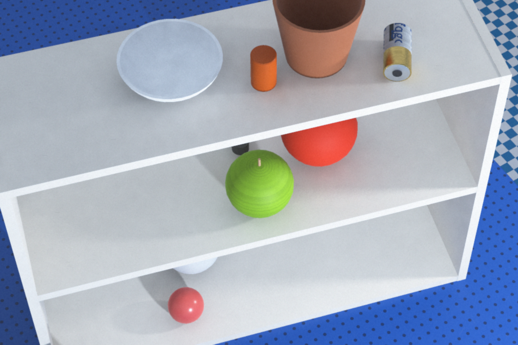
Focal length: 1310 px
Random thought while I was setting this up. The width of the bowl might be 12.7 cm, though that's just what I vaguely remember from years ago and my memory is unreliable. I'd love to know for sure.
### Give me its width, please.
9.5 cm

